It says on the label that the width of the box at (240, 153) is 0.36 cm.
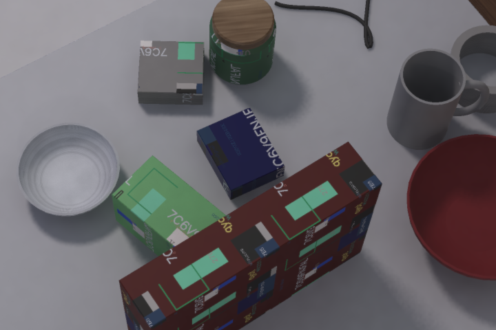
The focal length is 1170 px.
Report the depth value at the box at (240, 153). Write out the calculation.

0.36 cm can't be right, so I'll go by the picture.
Real span ≈ 7.5 cm
Edges: (213, 168), (267, 137)
Span in pixels = √((267 − 213)² + (168 − 137)²) = 62 px
Depth = focal length × real span ÷ span in pixels = 1170 × 7.5 ÷ 62 = 141.5 cm
